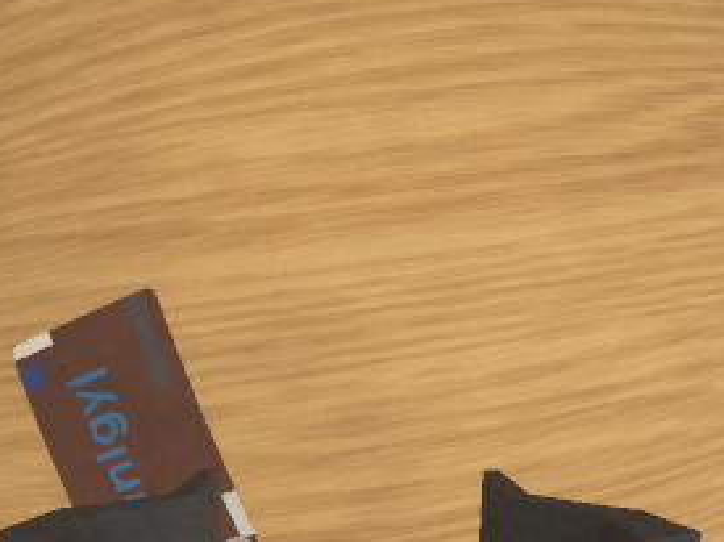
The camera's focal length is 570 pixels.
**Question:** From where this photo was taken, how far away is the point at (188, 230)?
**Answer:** About 16.4 cm

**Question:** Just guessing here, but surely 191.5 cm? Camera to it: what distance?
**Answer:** About 16.4 cm

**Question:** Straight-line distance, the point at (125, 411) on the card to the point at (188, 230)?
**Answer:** About 5.8 cm

